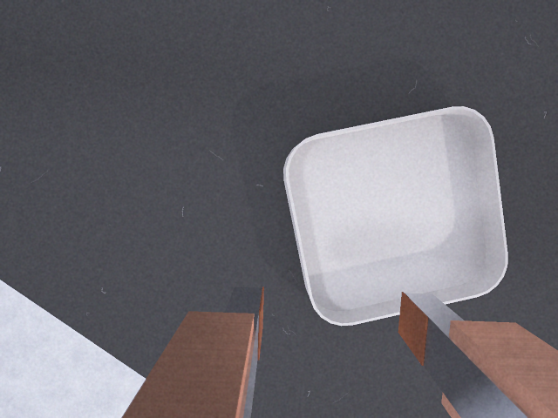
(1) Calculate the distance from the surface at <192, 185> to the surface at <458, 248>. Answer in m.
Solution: 0.231 metres
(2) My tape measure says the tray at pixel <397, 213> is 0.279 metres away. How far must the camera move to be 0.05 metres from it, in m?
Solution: That comes to 0.229 metres.
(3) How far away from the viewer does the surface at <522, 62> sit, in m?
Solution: 0.274 metres from the camera.
